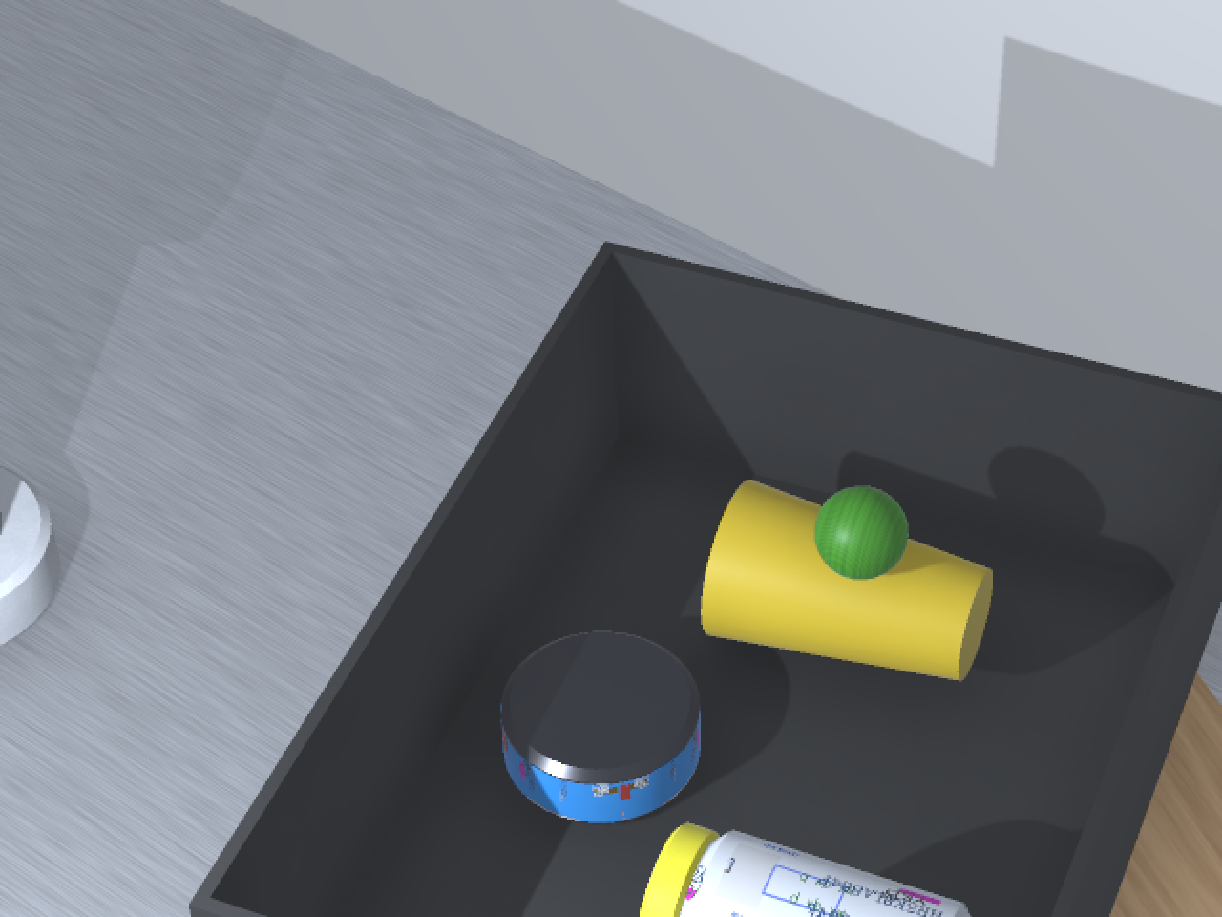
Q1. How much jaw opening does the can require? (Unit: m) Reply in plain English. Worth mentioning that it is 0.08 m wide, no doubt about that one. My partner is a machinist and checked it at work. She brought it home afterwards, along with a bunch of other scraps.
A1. Measured across, the can comes to 0.08 m.

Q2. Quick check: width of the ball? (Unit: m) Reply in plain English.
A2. The physical width of the ball comes out to 0.04 m.

